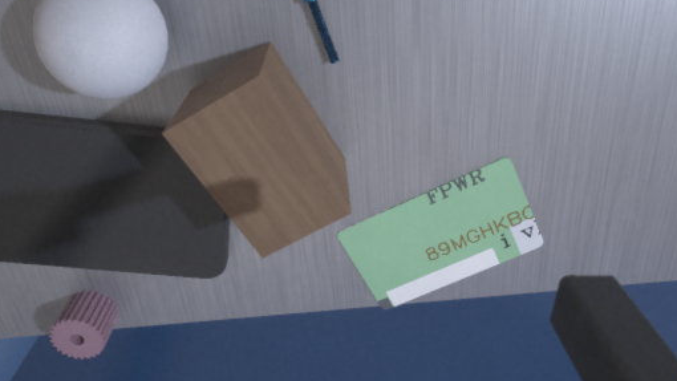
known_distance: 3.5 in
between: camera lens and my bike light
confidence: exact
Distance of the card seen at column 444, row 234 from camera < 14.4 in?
yes

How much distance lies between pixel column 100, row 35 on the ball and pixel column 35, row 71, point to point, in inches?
approx. 2.6 in

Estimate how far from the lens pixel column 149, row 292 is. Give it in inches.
approx. 10.3 in

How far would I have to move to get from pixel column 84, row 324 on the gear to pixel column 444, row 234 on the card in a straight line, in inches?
approx. 6.8 in

